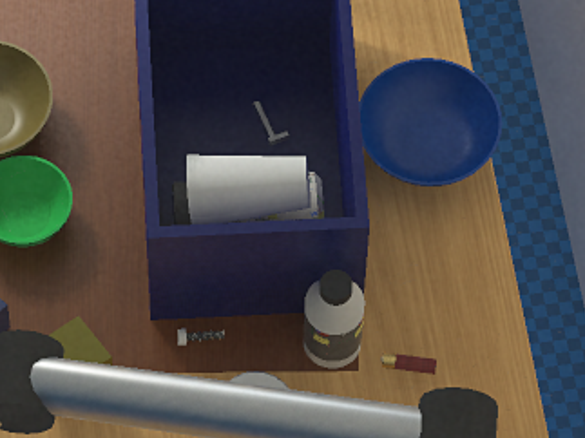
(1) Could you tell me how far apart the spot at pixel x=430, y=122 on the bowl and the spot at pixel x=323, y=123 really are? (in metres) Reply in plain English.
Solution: The spot at pixel x=430, y=122 on the bowl and the spot at pixel x=323, y=123 are 0.1 meters apart.
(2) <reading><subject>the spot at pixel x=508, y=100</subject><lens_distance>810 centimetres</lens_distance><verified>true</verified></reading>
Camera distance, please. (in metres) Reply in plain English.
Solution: The camera is separated from the spot at pixel x=508, y=100 by 8.1 meters.
